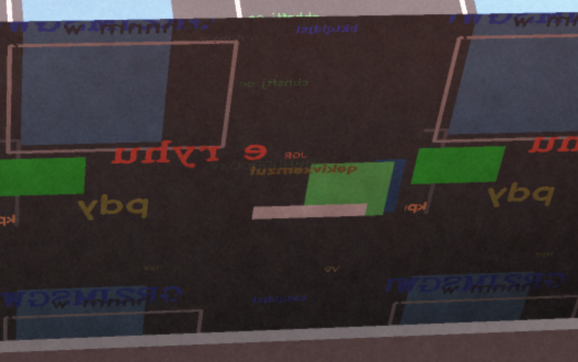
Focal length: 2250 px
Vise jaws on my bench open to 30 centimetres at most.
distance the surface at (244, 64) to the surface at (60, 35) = 4.4 centimetres
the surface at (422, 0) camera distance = 52.1 centimetres
